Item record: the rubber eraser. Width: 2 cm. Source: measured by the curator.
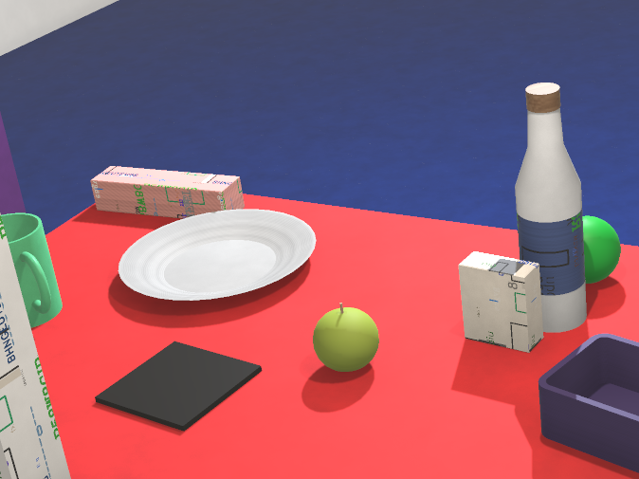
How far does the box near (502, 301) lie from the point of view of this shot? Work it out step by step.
Real size ≈ 7.4 cm
Edges: (462, 304), (541, 299)
Size in pixels = √((541 - 462)² + (304 - 299)²) = 79 px
Focal length ≈ 1360 px
Distance = focal length × real size / size in pixels = 1360 × 7.4 / 79 = 127.4 cm
